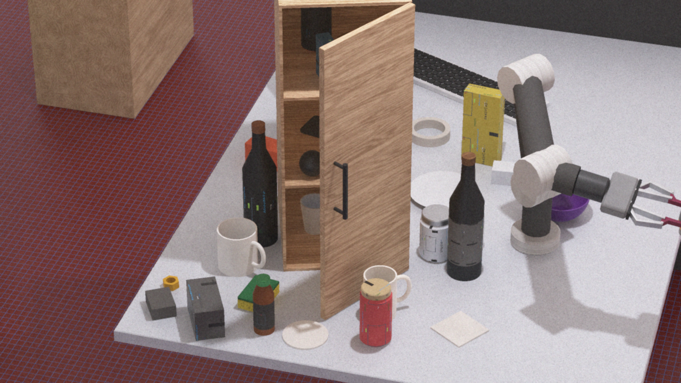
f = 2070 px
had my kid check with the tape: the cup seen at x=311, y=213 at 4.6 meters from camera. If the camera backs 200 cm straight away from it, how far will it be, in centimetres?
660 cm
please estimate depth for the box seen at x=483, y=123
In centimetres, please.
roughly 483 cm
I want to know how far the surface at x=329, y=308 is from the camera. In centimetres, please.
roughly 438 cm
